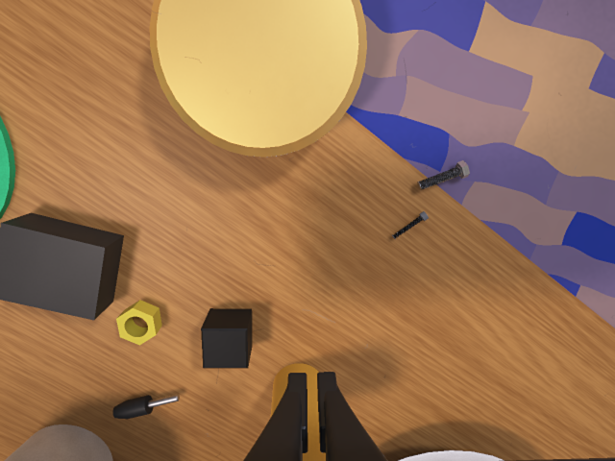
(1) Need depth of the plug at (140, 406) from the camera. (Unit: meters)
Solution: 0.216
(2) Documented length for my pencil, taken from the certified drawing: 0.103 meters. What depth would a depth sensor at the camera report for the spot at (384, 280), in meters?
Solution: 0.211
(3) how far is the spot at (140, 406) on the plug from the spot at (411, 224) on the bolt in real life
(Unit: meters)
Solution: 0.183
